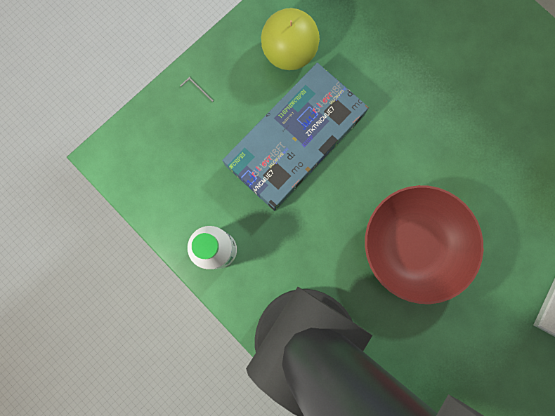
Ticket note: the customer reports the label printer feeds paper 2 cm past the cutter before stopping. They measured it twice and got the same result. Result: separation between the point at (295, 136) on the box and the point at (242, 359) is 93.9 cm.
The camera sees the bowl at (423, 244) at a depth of 61.8 cm.
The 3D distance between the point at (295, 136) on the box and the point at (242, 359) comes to 93.9 cm.
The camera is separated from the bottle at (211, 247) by 50.8 cm.
